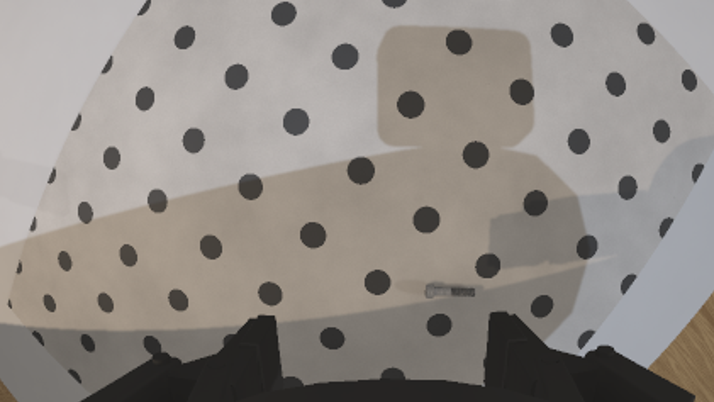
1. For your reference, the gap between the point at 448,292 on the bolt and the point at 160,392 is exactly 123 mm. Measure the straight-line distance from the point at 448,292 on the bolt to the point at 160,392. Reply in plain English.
Going straight from the point at 448,292 on the bolt to the point at 160,392 covers 123 mm.
